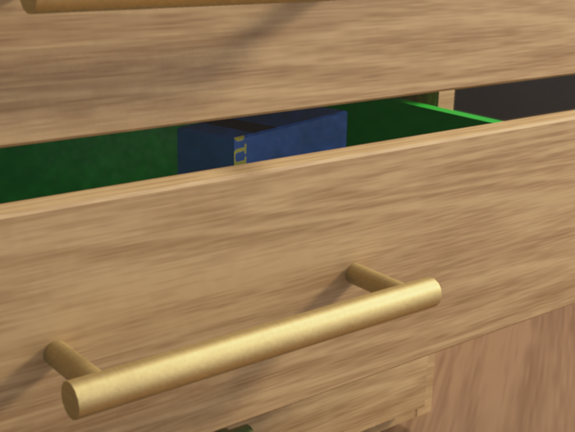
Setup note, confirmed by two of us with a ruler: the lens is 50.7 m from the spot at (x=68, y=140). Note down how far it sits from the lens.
Roughly 50.7 centimetres. The 50.7 m figure must have the wrong number or unit.
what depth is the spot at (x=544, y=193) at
roughly 42.7 centimetres
